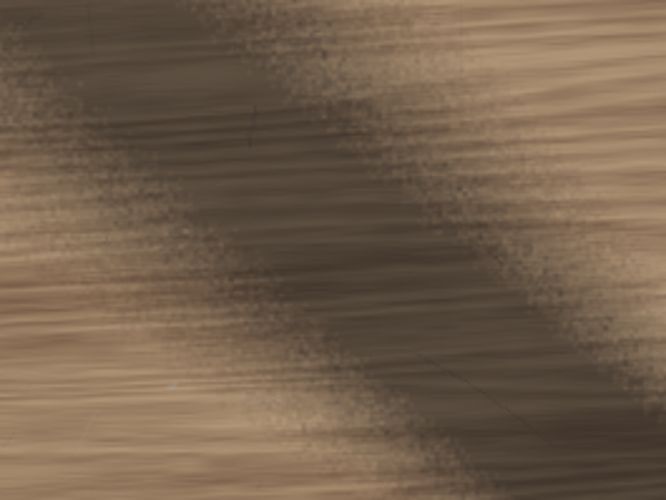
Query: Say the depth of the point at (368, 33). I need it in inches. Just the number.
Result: 15
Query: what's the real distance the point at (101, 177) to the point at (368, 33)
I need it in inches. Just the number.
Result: 3.3
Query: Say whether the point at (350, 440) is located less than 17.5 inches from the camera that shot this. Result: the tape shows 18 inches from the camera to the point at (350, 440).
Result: no
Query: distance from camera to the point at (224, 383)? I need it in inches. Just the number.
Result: 17.5
